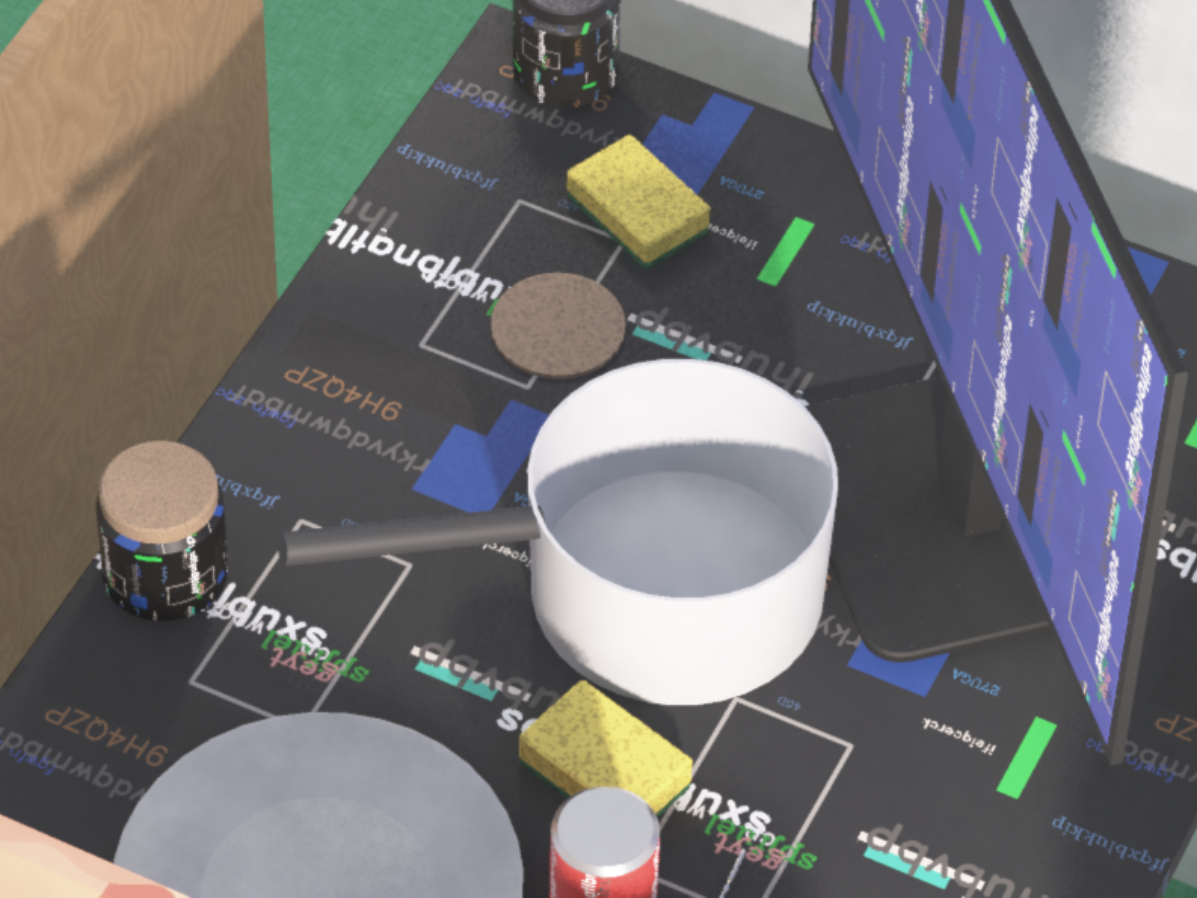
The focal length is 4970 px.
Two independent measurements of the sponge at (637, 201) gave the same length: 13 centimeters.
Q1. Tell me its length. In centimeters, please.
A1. The answer is 13 centimetres.

